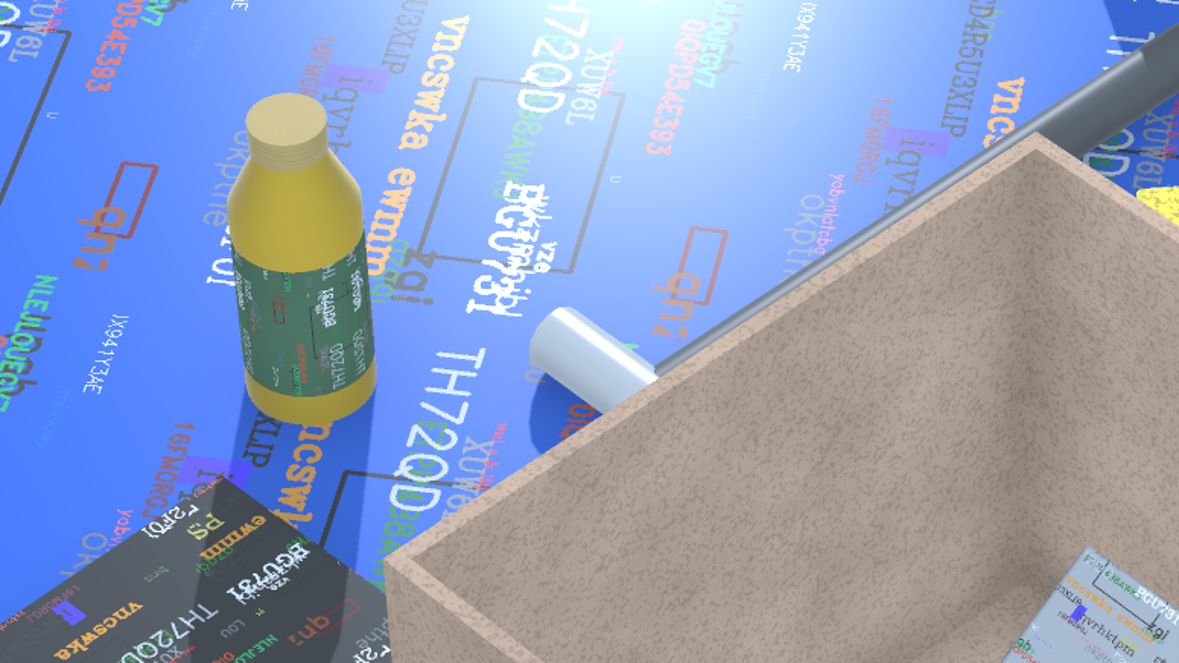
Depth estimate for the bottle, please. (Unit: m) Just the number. 2.05
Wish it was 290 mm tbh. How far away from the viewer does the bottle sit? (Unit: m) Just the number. 2.05
